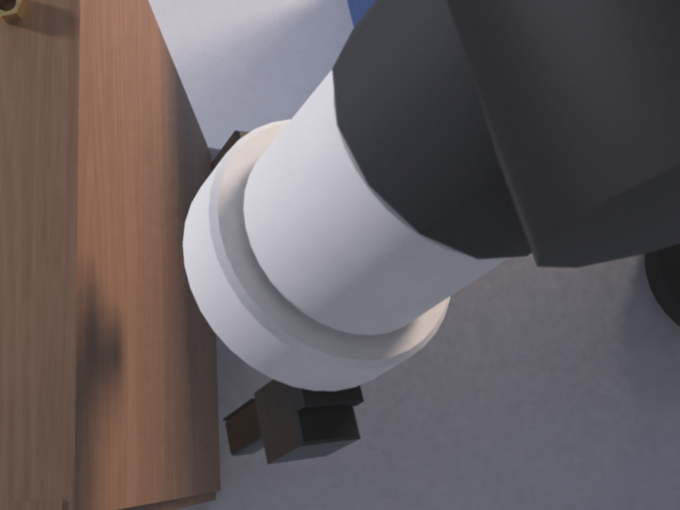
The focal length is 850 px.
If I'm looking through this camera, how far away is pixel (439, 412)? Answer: Around 60 cm.
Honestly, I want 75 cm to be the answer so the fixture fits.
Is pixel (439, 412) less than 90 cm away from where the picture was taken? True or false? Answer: True.
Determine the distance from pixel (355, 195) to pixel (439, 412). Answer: Around 43 cm.
